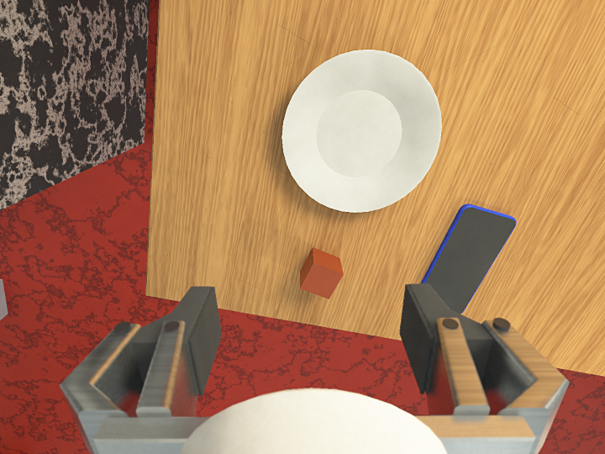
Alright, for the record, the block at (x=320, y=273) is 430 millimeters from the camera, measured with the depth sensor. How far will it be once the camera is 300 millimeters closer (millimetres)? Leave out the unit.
130
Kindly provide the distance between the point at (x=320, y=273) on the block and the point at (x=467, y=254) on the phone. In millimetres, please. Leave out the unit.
201
